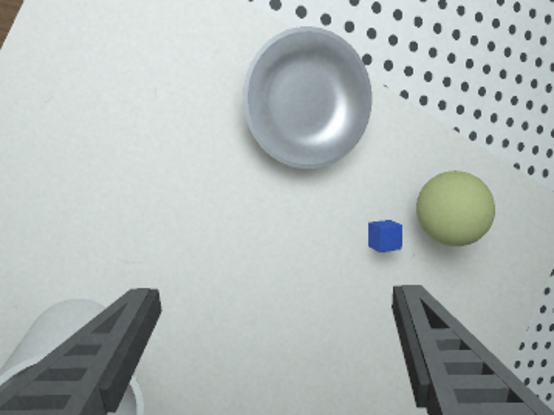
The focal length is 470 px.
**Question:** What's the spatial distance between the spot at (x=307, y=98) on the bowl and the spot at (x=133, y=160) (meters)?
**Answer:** 0.118 metres.

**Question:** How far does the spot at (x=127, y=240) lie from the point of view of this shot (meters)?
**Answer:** 0.297 metres.

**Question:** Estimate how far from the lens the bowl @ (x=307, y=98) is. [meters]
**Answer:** 0.312 metres.

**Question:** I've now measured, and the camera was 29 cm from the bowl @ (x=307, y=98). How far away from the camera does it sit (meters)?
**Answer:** 0.29 metres.

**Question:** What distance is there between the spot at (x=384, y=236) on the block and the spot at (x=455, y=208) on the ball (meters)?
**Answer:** 0.05 metres.

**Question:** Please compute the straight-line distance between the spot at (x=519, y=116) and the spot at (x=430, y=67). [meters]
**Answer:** 0.095 metres.

